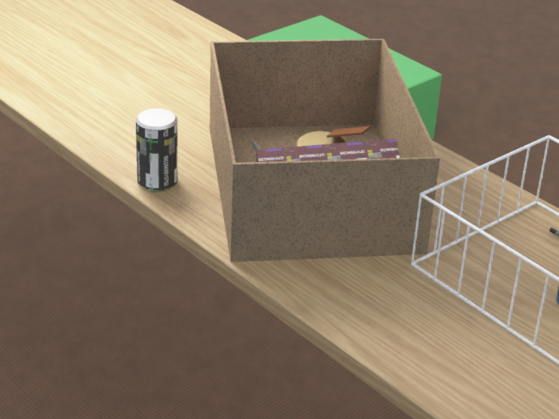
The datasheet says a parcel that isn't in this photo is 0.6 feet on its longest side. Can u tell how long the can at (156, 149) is Roughly 0.4 feet.
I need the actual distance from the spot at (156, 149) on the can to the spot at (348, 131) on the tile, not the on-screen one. About 1.1 feet apart.
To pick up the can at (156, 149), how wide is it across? Roughly 0.2 feet.
